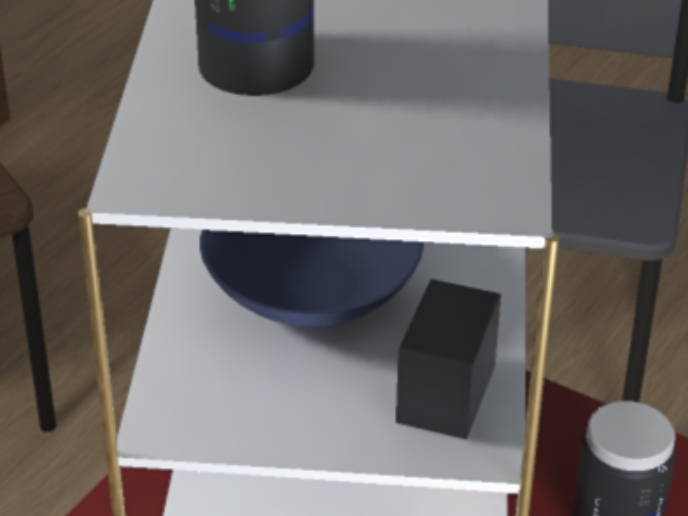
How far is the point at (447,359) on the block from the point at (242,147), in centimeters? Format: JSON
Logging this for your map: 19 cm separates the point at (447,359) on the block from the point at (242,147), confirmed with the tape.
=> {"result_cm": 19}
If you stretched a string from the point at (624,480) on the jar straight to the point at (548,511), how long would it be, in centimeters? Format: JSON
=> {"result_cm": 13.3}
